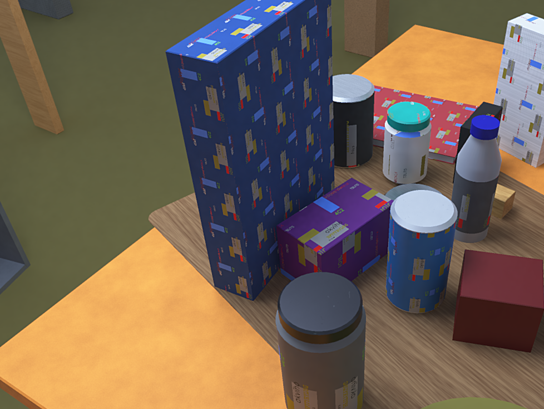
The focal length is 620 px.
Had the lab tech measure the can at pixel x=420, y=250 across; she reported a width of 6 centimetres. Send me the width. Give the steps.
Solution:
Real size ~ 6.0 cm (as stated)
There's nothing to calculate: the width is 6.0 cm.
